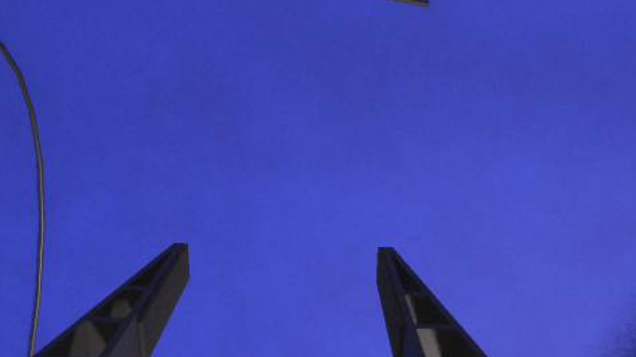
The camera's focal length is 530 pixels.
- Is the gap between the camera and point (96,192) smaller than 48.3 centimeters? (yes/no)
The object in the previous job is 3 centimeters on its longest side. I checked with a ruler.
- Yes
